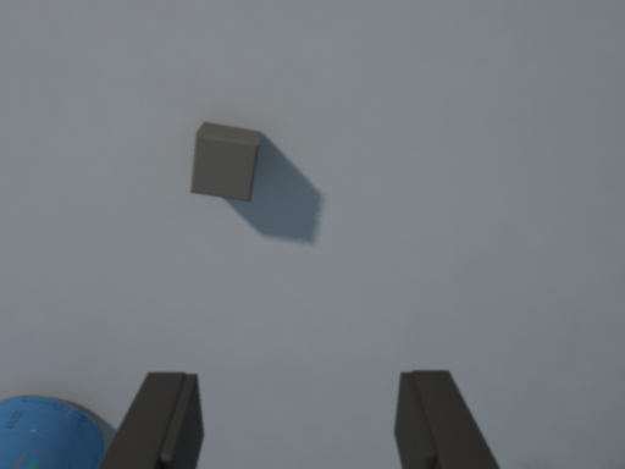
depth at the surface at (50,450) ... 224 mm
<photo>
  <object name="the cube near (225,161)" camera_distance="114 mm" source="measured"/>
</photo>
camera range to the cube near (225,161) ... 114 mm
